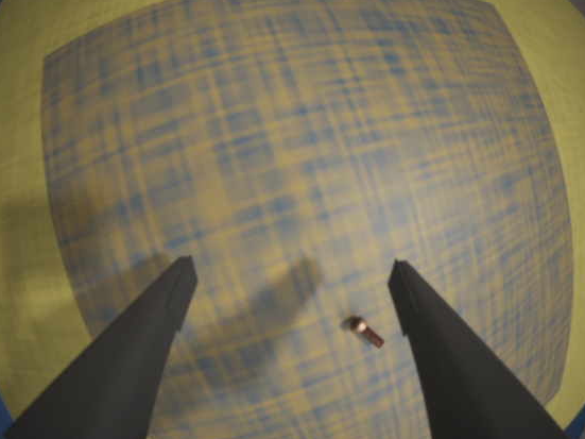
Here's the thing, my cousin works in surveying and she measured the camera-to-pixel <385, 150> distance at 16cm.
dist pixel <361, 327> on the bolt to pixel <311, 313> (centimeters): 3
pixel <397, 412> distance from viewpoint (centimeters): 16
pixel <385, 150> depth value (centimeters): 16
